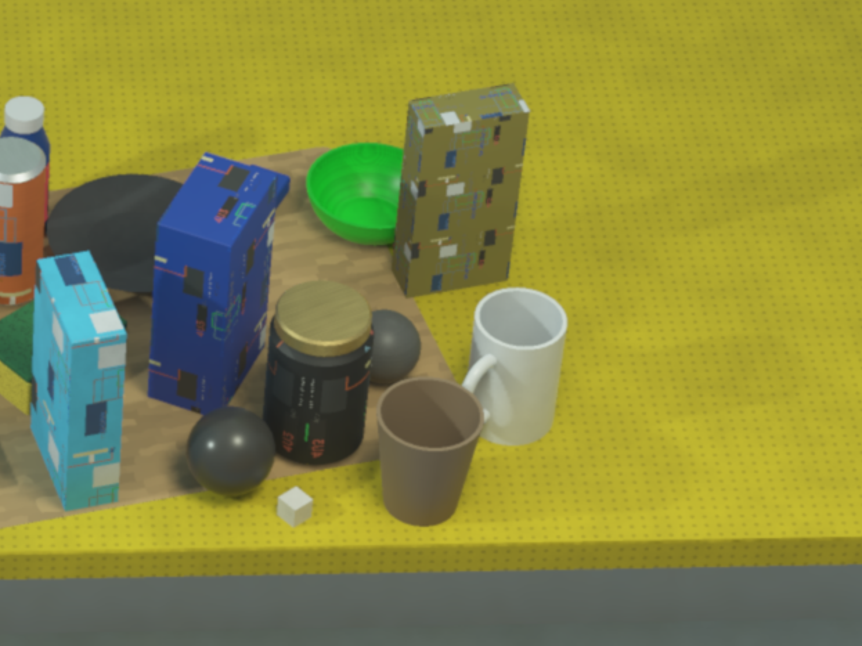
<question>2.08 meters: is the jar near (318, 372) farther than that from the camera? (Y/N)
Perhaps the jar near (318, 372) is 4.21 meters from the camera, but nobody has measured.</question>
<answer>Y</answer>
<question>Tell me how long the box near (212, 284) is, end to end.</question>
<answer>0.2 meters</answer>
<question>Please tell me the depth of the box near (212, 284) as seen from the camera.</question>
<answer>3.16 meters</answer>
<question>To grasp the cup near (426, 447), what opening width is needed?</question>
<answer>0.07 meters</answer>
